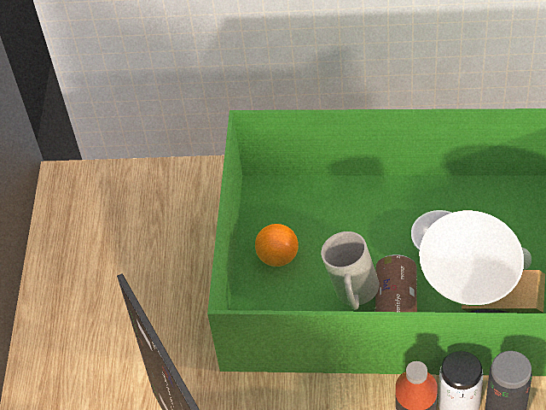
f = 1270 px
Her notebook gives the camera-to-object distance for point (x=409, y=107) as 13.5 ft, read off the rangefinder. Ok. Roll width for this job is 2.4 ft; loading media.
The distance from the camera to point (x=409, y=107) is 13.5 ft.
